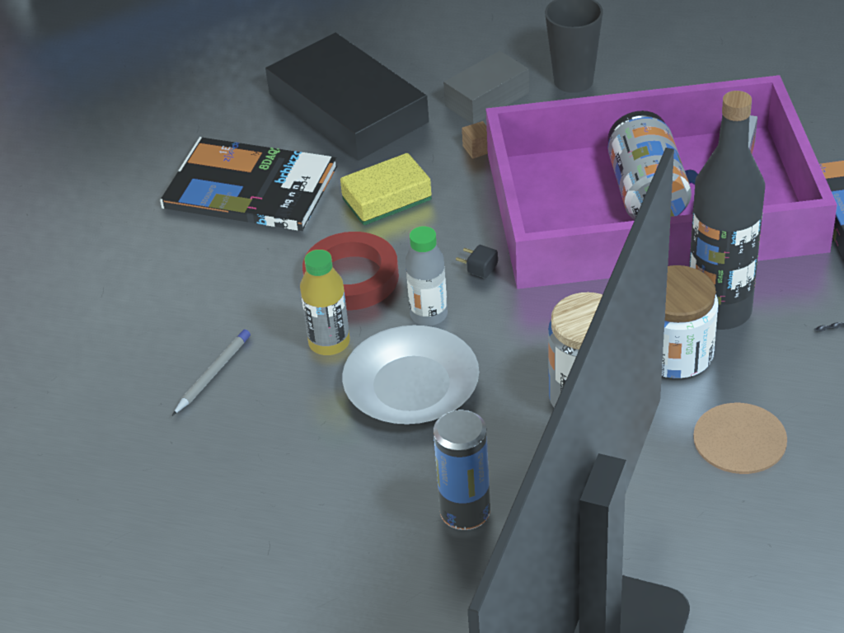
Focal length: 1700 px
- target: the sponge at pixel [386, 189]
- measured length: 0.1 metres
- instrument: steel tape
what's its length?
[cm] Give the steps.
Actual span = 10.0 cm (as stated)
No estimate is needed, so the answer is 10.0 cm.
